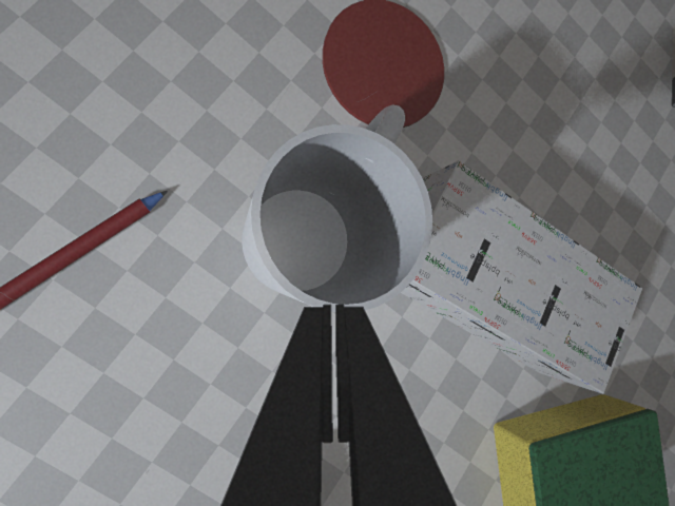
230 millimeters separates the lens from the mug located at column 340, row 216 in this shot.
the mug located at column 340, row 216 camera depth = 230 millimeters
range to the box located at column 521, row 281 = 209 millimeters
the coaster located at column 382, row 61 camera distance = 242 millimeters
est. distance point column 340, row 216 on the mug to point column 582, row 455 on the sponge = 201 millimeters
